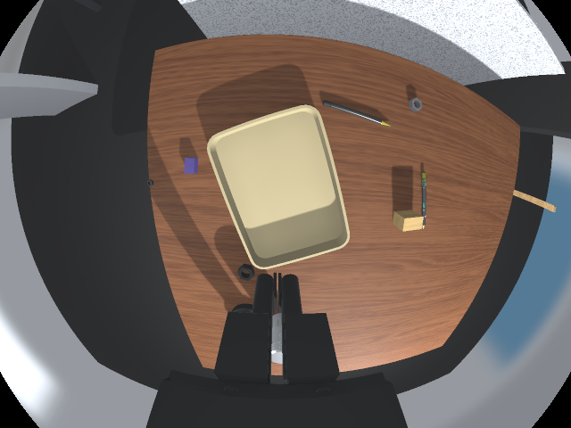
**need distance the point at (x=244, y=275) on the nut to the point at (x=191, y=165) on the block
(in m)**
0.257

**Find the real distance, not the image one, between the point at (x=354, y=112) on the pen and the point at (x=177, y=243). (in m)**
0.457

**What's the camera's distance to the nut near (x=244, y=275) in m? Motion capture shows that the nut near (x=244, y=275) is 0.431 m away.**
0.431

